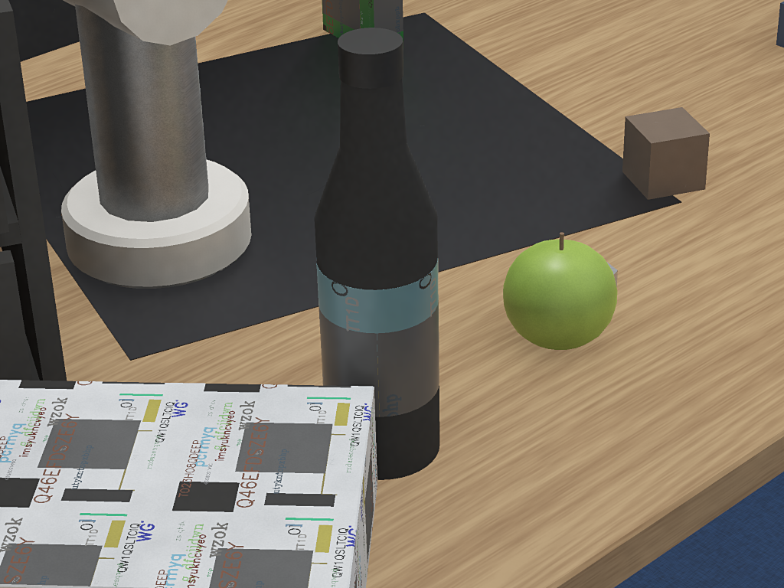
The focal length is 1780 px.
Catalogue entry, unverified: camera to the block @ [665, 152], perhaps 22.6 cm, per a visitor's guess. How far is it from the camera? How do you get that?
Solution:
Real span: about 5.9 cm
Endpoints: (623, 160), (708, 146)
Span in pixels = sqrt((708 - 623)^2 + (160 - 146)^2) = 86 px
Depth = focal length * real span / span in pixels = 1780 * 5.9 / 86 = 122.1 cm
